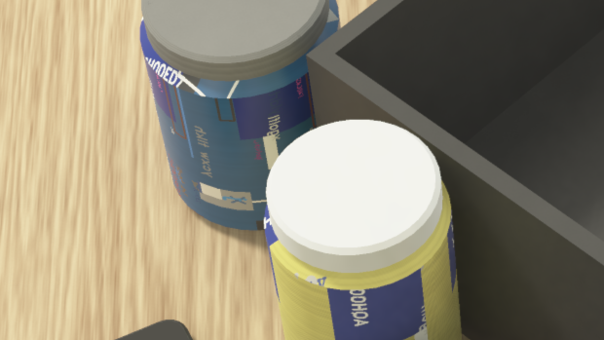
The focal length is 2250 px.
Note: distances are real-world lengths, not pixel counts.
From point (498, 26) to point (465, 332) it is 14 centimeters.
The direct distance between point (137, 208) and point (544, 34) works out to 20 centimeters.
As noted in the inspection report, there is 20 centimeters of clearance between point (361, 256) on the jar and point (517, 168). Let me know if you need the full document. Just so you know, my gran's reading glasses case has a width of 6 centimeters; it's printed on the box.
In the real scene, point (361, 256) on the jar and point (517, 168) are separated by 20 centimeters, point to point.
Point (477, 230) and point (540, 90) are 17 centimeters apart.
